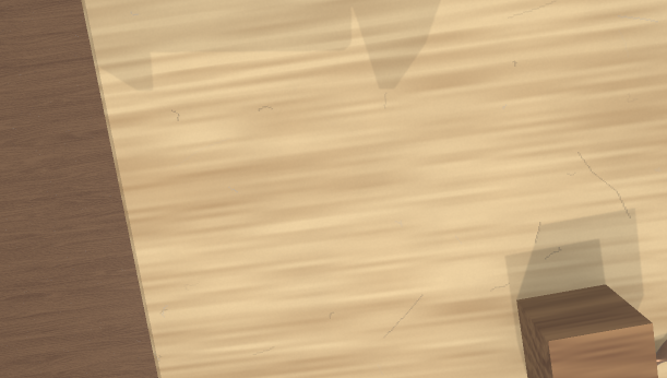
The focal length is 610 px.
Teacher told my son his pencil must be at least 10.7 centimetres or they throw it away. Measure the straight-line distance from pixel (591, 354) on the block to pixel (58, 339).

I'd say 126.8 centimetres.

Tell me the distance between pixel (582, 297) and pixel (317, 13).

14 centimetres or so.

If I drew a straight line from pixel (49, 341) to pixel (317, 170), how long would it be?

Just about 123.3 centimetres.

